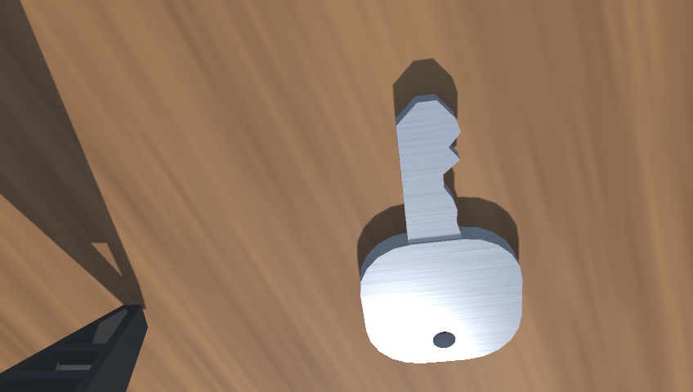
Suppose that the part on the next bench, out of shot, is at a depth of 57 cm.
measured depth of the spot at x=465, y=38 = 7.3 cm
